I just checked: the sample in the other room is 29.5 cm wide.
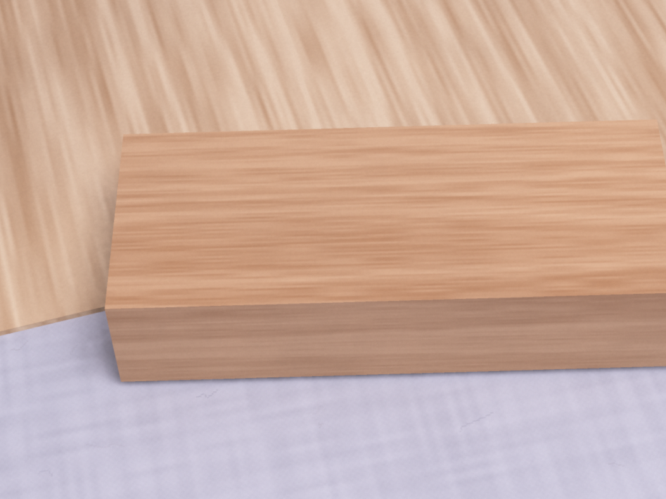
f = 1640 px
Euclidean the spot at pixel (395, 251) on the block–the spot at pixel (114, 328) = 5.9 cm
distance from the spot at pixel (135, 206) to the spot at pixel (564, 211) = 8.9 cm
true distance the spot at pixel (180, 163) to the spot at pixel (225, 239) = 2.4 cm
